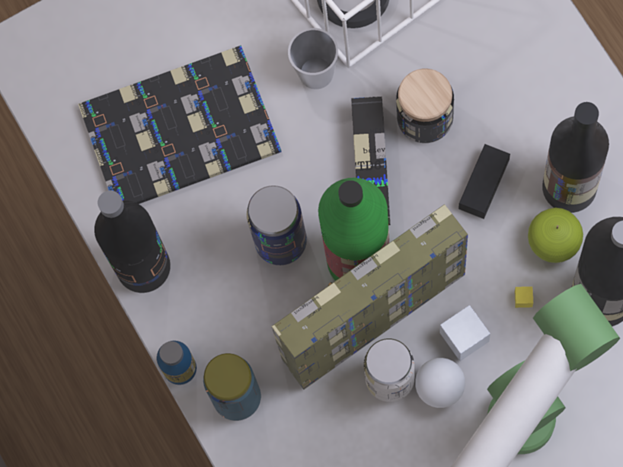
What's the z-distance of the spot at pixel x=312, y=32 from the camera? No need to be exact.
2.7 meters

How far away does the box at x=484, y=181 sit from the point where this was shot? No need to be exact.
2.7 meters

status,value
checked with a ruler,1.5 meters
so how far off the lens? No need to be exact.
1.5 meters

